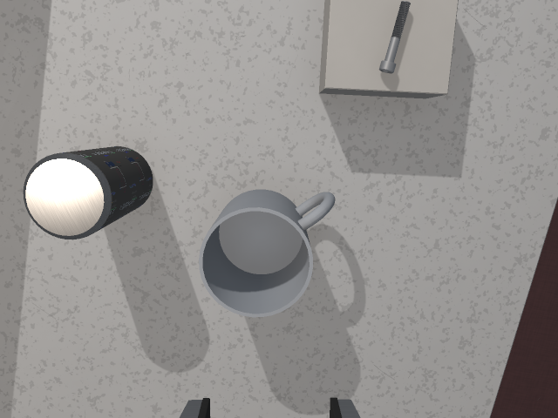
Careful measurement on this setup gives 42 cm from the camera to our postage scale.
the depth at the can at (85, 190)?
33.3 cm.

